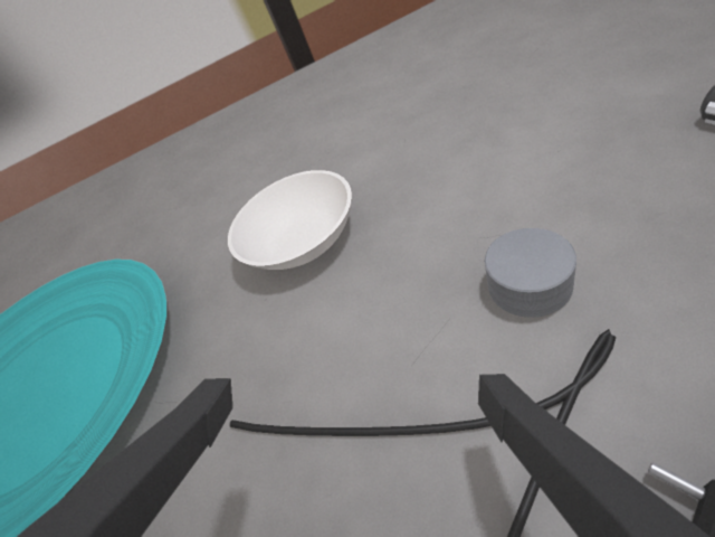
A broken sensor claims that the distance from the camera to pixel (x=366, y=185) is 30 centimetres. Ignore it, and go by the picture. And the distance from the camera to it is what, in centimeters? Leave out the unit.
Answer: 33.2
